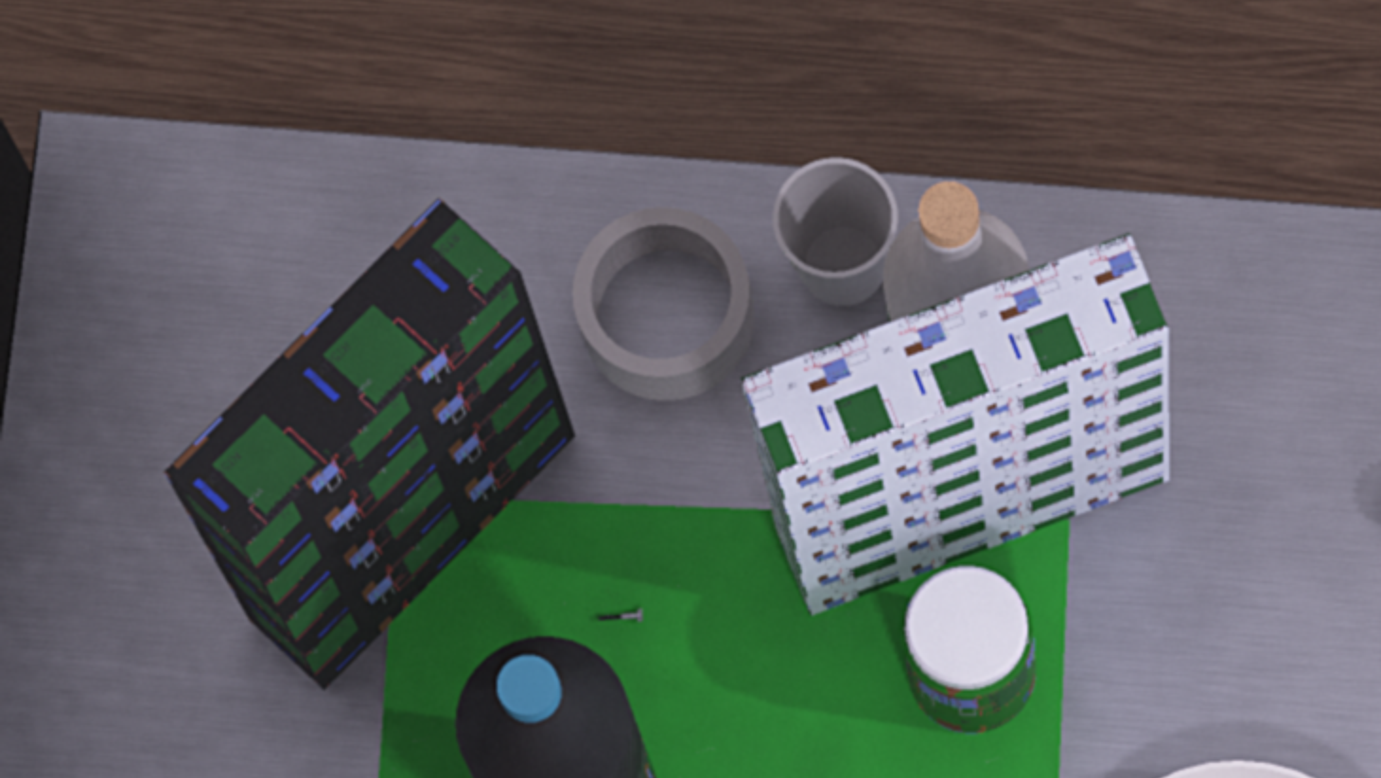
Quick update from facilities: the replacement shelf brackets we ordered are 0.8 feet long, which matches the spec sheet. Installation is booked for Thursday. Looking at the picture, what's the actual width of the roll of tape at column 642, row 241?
I'd say 0.3 feet.
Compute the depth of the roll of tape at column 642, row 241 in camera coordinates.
11.7 feet from the camera.
